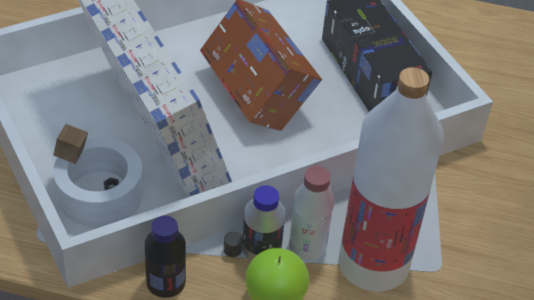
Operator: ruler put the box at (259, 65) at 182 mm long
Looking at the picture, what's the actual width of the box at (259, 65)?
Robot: 117 mm
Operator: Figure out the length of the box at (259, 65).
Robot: 182 mm
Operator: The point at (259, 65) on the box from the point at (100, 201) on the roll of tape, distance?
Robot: 311 mm
